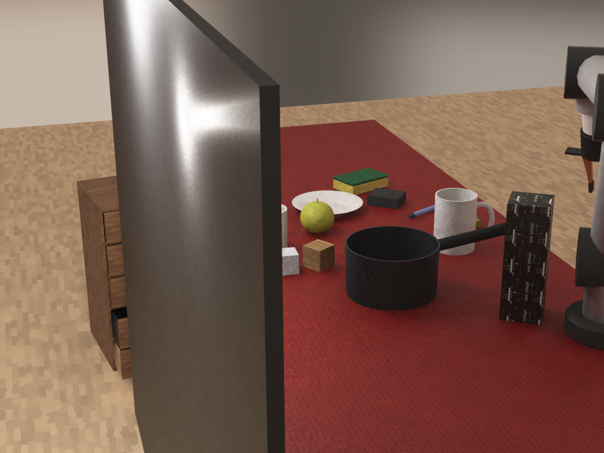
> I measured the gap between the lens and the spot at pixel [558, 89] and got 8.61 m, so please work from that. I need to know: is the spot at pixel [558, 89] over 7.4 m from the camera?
Yes
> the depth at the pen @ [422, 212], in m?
2.69
